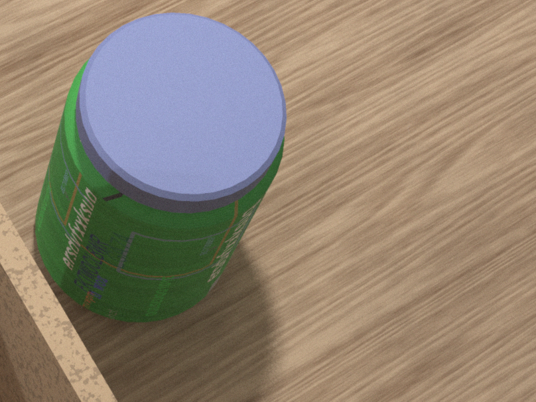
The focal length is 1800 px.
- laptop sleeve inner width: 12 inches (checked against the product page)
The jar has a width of 3.2 inches.
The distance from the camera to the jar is 25.8 inches.
